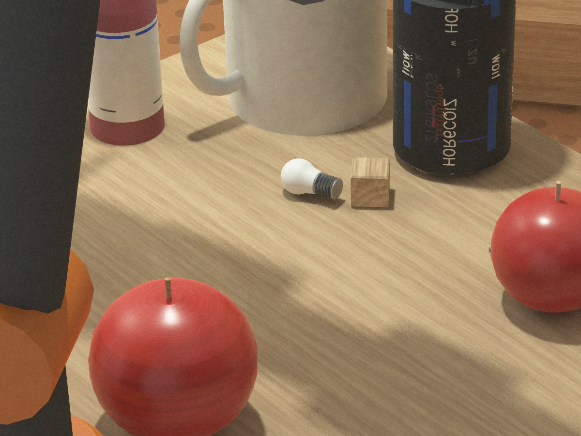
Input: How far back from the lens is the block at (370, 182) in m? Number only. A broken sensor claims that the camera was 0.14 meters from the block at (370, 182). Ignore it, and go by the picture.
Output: 1.141
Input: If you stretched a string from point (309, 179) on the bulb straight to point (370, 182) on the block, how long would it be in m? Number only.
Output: 0.033
